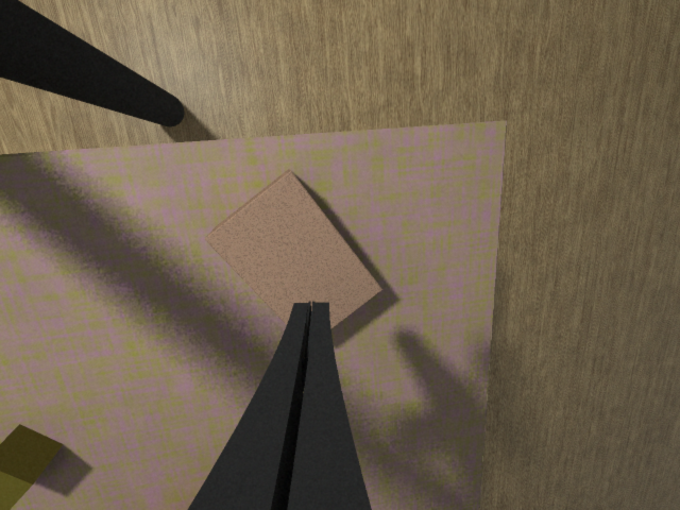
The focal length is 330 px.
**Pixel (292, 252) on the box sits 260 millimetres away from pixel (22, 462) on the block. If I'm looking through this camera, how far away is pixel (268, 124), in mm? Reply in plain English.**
941 millimetres from the camera.

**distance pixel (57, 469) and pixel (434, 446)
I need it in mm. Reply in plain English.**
I get 349 millimetres.

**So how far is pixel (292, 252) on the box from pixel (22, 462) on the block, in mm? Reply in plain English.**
According to the information above, 260 millimetres.

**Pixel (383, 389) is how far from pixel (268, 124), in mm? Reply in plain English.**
I get 839 millimetres.

